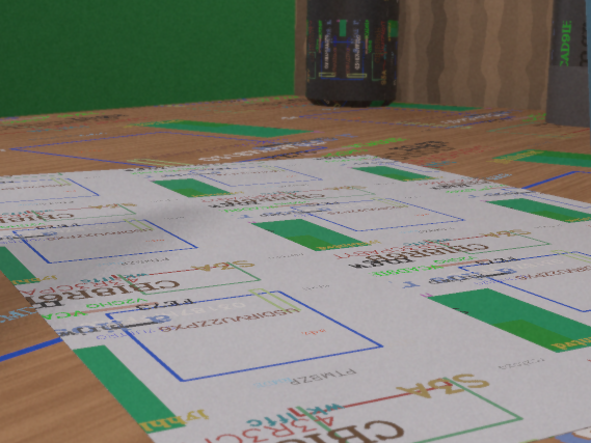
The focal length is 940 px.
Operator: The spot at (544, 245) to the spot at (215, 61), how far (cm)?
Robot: ~347.7 centimetres
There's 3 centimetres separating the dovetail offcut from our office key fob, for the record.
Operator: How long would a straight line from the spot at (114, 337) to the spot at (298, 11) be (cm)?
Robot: ~77.2 centimetres
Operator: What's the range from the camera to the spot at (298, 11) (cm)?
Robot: ~92.2 centimetres
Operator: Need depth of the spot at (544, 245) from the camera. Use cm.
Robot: ~27.2 centimetres
